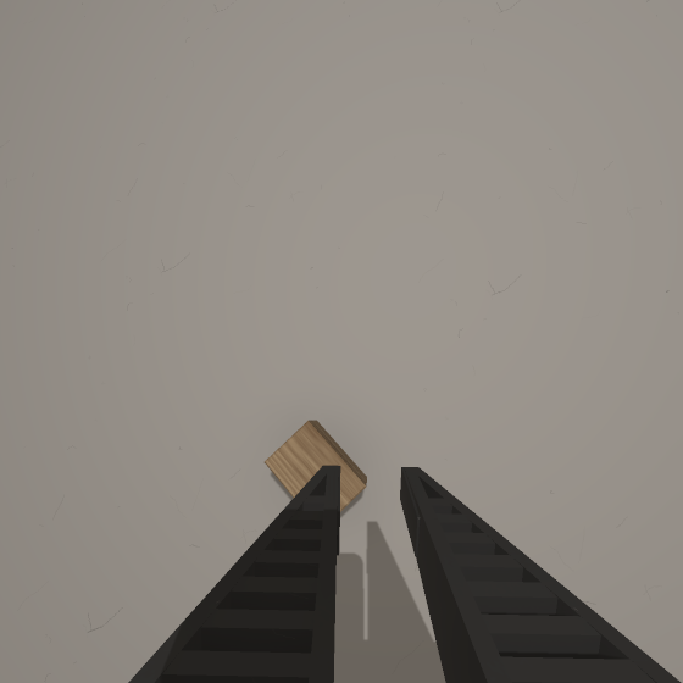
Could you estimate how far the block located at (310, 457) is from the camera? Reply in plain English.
The camera is separated from the block located at (310, 457) by 21.4 cm.
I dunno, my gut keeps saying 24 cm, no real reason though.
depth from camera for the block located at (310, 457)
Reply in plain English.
The block located at (310, 457) sits 21.4 cm from the camera.
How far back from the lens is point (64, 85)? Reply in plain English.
The camera depth at point (64, 85) is 33 cm.
